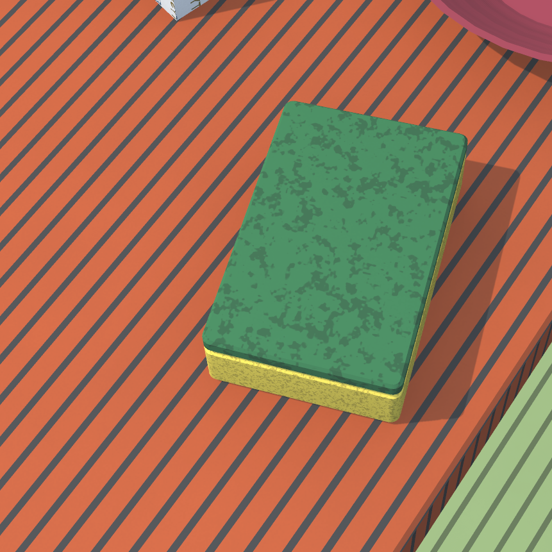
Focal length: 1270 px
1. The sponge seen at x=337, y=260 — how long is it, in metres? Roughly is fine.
About 0.1 m
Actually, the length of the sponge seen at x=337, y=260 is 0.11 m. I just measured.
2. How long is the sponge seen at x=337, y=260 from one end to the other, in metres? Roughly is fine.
0.11 m
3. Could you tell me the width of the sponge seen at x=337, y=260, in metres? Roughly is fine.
About 0.07 m
